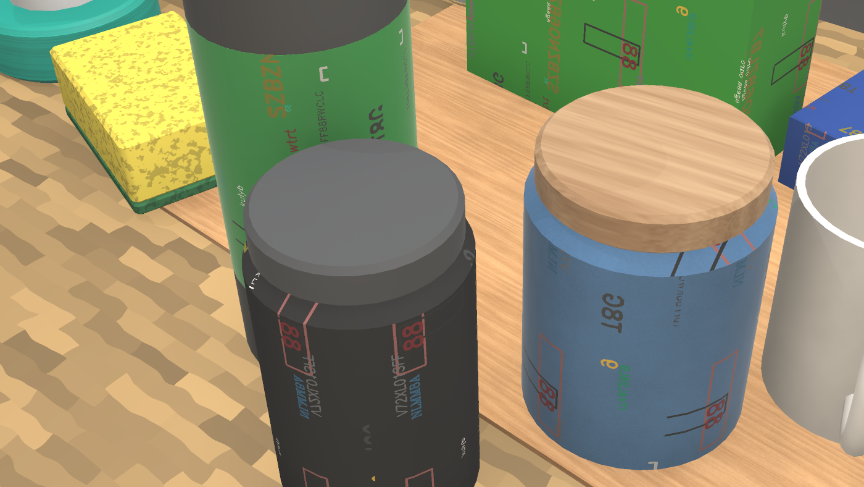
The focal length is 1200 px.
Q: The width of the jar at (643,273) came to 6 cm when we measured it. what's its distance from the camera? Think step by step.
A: True size = 6.0 cm, as given
Opposite edges: (522, 255), (761, 298)
Size in the image = √((761 - 522)² + (298 - 255)²) = 243 px
Depth = focal length · true size / size in the image = 1200 · 6.0 / 243 = 29.6 cm
